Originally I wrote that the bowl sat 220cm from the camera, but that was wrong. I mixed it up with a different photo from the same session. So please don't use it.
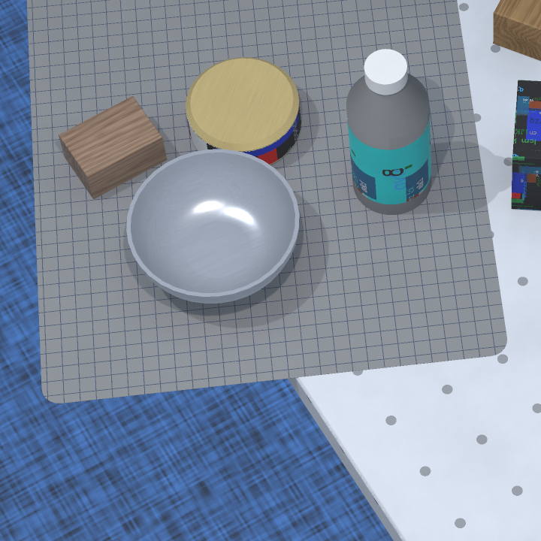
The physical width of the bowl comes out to 12cm.
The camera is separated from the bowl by 179cm.
